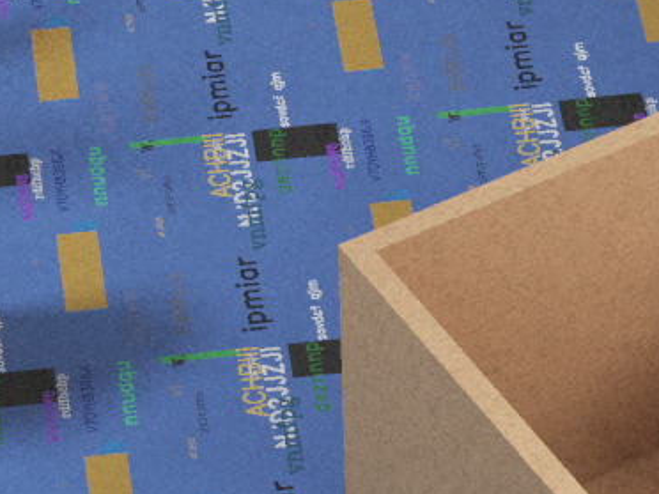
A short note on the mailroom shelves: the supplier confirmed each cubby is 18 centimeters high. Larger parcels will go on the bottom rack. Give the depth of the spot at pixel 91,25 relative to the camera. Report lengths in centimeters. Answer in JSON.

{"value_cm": 299}

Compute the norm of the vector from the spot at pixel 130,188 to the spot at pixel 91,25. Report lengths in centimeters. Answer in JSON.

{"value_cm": 14}

